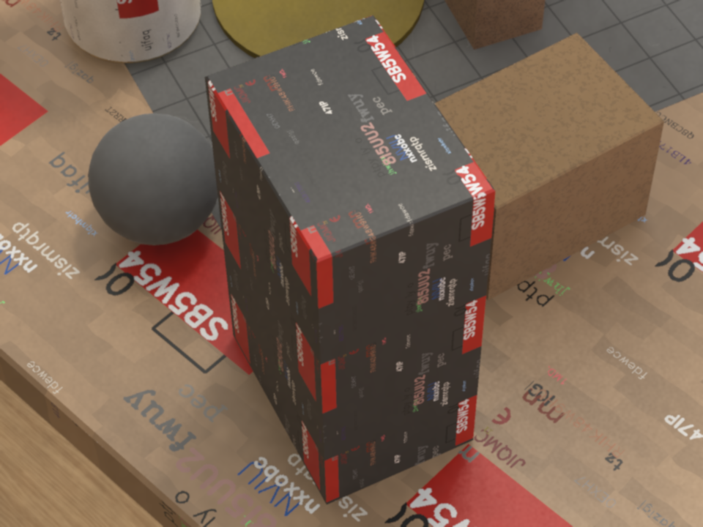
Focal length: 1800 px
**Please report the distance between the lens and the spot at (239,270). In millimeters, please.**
701

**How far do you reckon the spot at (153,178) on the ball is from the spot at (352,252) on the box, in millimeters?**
183

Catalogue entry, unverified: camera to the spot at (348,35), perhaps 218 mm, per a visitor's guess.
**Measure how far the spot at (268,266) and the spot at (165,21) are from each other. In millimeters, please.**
225

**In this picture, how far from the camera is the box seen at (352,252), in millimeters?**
590

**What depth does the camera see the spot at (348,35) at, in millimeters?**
643

